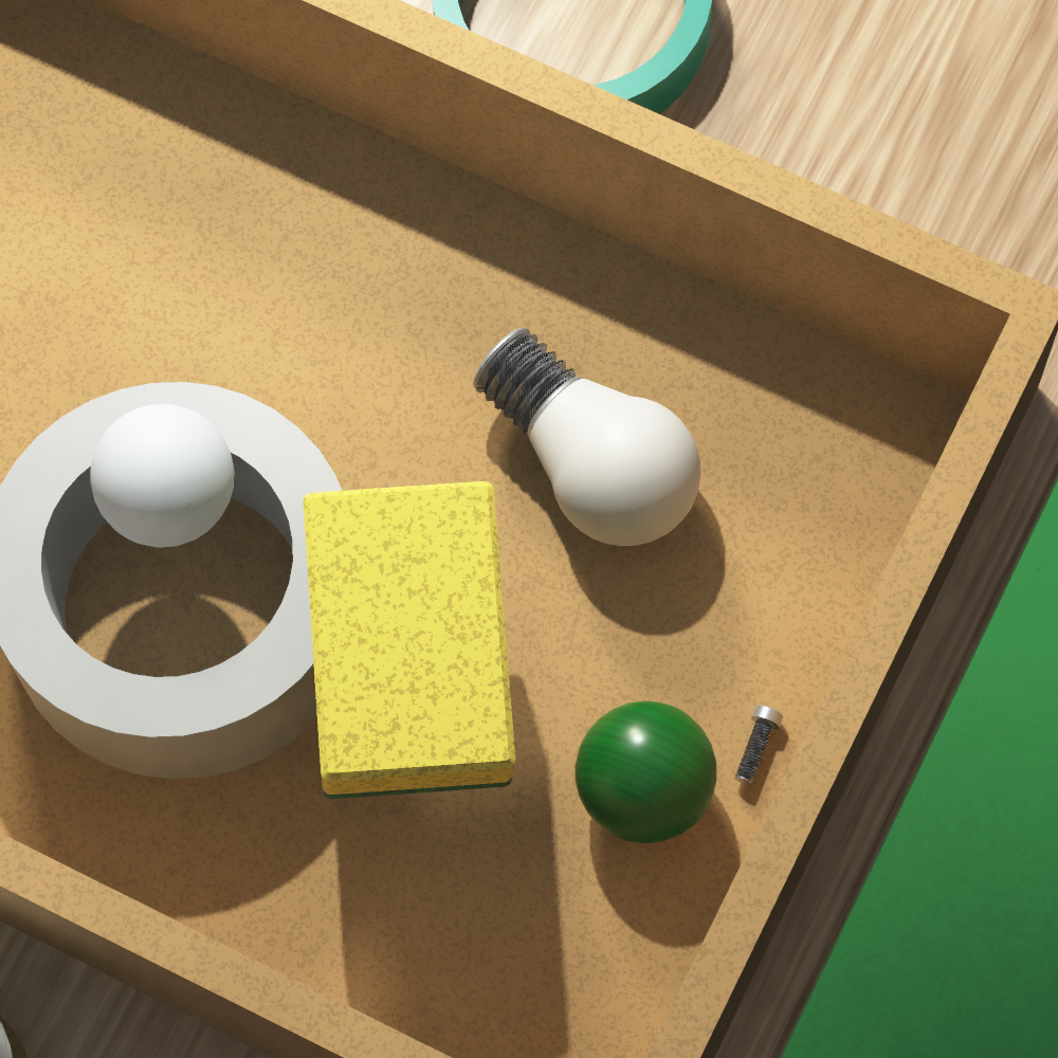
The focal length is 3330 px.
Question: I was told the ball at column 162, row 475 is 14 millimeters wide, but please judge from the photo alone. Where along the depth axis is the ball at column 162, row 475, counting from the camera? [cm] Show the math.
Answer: True span ≈ 4.2 cm
Edge pixels: (90, 475), (233, 475)
Span in the image = 233 - 90 = 143 px
Depth = focal length * true span / span in the image = 3330 * 4.2 / 143 = 97.8 cm
